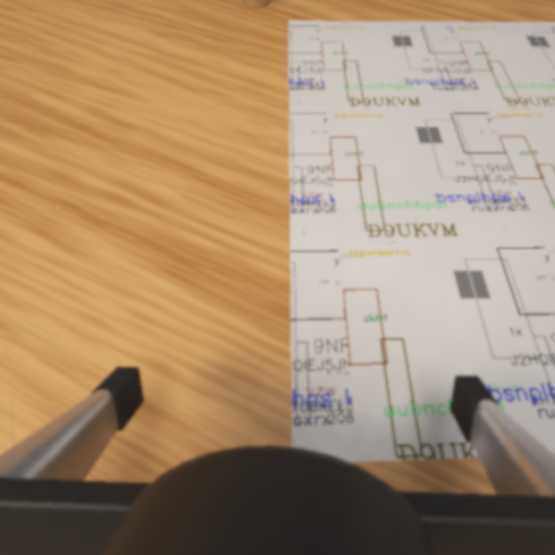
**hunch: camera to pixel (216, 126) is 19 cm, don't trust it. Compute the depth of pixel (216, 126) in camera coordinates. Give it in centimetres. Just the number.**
22.1

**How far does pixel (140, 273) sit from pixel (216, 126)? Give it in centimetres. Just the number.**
10.3

